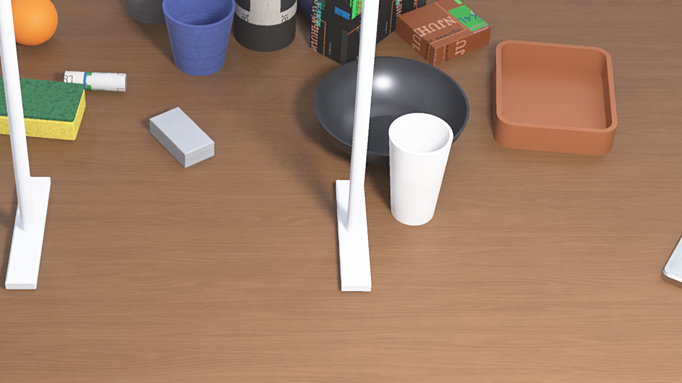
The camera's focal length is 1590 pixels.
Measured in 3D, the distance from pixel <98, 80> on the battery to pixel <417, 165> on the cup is 0.4m.
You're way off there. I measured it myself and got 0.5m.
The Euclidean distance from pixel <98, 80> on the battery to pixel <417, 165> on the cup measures 0.5m.
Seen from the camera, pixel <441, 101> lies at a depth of 2.2m.
